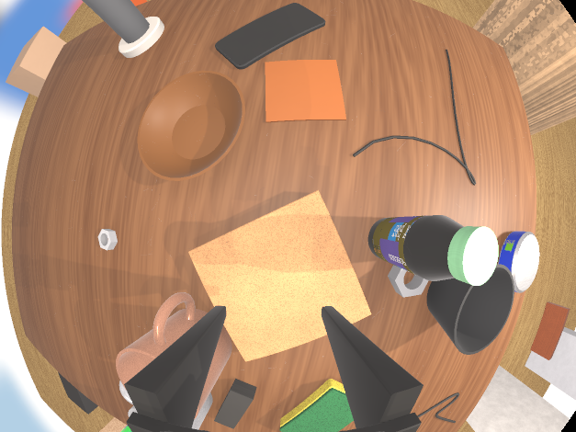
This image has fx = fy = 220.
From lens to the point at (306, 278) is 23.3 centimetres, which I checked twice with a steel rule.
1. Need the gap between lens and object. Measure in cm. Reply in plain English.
The camera is 23.3 cm from the point at (306, 278).
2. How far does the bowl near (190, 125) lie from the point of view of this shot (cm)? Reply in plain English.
The depth is 26.9 cm.
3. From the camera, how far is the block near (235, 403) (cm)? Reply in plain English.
23.1 cm from the camera.
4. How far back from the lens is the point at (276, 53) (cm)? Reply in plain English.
27.1 cm from the camera.
